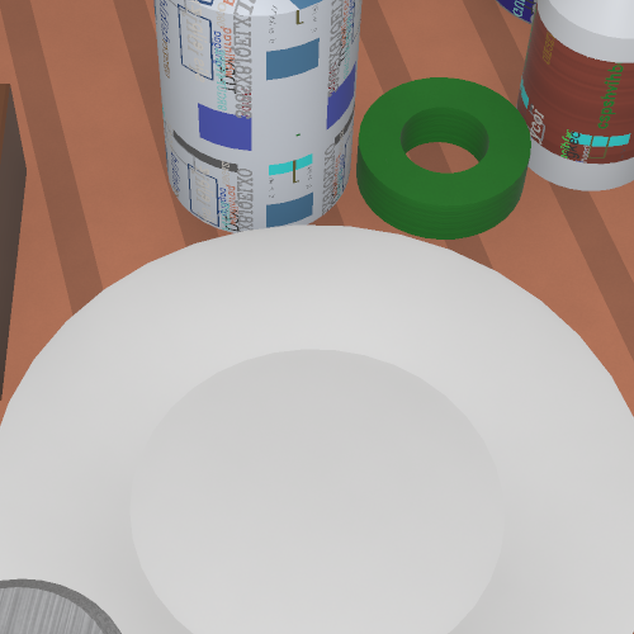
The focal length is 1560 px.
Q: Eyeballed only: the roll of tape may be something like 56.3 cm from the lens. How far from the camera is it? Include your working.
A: Actual size ≈ 6.0 cm
Endpoints: (358, 148), (527, 169)
Size in the image = √((527 - 358)² + (169 - 148)²) = 170 px
Distance = focal length · actual size / size in the image = 1560 · 6.0 / 170 = 55.1 cm
